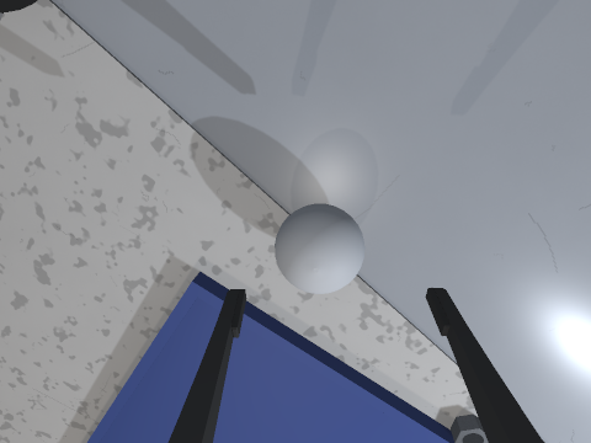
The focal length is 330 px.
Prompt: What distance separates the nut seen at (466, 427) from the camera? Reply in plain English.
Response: The camera is separated from the nut seen at (466, 427) by 20.4 centimeters.

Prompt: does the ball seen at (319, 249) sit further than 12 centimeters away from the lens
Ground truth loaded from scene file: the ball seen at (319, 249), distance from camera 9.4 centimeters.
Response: No

